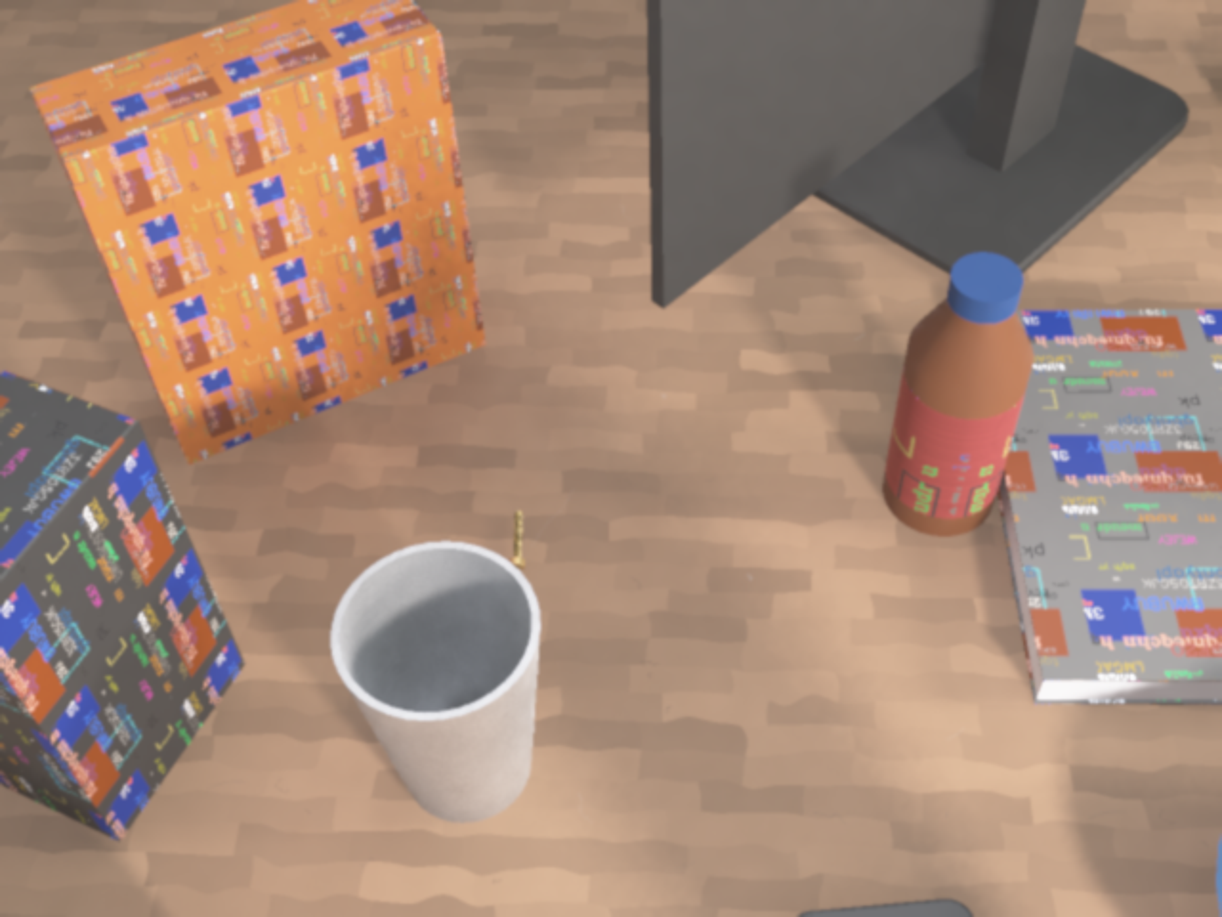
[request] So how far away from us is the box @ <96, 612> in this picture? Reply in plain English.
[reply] The camera is 56.1 cm from the box @ <96, 612>.
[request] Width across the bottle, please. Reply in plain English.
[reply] That'd be about 5.3 cm.
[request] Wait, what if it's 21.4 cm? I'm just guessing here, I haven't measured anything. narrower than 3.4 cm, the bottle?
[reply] No
